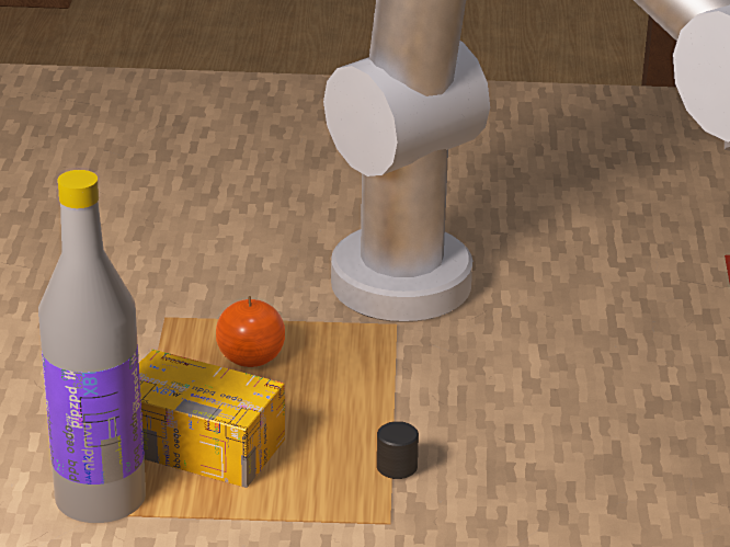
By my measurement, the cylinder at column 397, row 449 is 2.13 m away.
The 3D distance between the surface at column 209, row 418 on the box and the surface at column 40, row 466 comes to 0.2 m.
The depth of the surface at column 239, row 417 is 2.11 m.
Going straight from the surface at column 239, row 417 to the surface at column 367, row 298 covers 0.35 m.
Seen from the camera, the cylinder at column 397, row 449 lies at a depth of 2.13 m.
